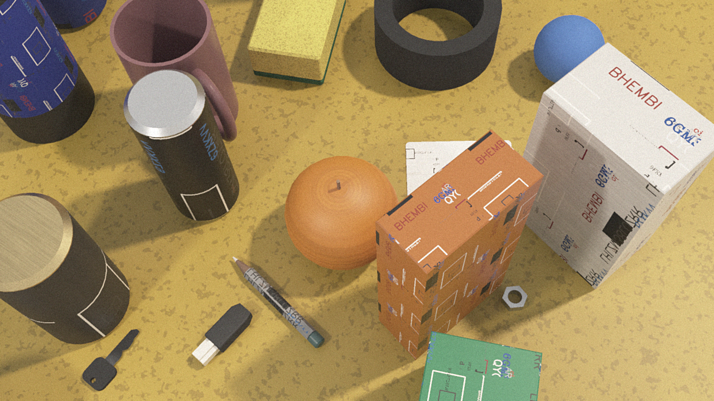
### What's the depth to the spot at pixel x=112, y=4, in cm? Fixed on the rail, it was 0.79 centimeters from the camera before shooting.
I think there's been a mix-up: it looks like 69.2 centimeters, not 0.79 centimeters.

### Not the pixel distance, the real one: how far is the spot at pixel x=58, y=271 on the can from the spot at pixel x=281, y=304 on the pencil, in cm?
Around 16.1 centimeters, point to point.

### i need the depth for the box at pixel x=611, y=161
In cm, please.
Maybe 43.3 centimeters.

